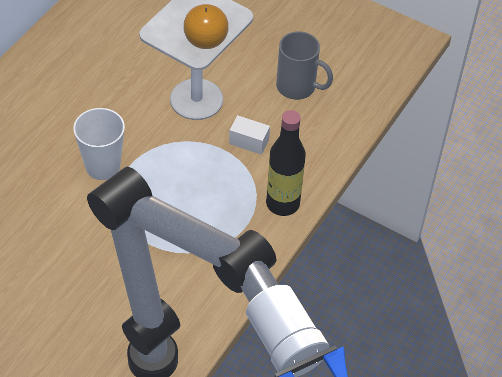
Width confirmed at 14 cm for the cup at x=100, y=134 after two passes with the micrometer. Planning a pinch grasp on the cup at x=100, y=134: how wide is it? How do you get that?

Real span = 14.0 cm (given)
So the width is 14.0 cm.
